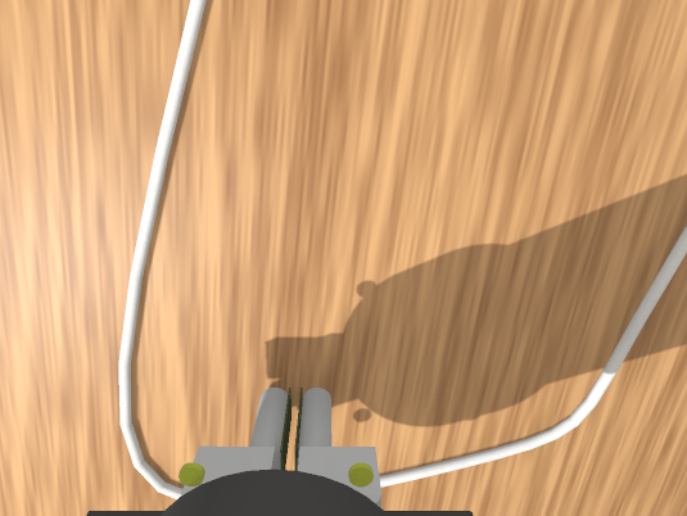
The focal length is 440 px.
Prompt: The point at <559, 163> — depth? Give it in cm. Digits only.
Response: 12.5

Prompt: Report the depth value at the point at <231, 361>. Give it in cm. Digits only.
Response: 14.1

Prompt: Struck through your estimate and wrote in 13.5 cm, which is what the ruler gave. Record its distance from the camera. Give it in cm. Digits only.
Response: 13.5

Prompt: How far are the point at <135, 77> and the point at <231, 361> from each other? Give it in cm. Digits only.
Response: 8.4

